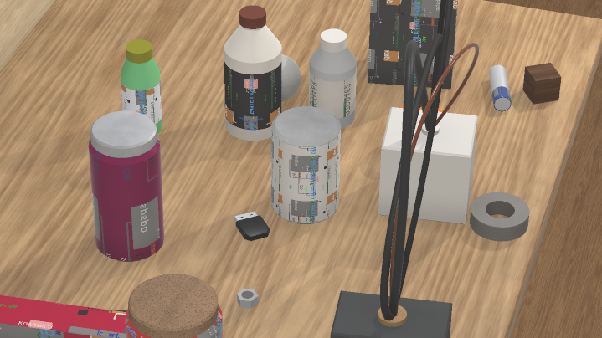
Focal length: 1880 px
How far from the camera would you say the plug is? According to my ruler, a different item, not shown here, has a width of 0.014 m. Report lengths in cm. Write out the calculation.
Physical span ≈ 3.0 cm
Edges: (238, 229), (264, 223)
Span in pixels = √((264 − 238)² + (229 − 223)²) = 27 px
Distance from the camera = focal length × physical span ÷ span in pixels = 1880 × 3.0 ÷ 27 = 208.9 cm
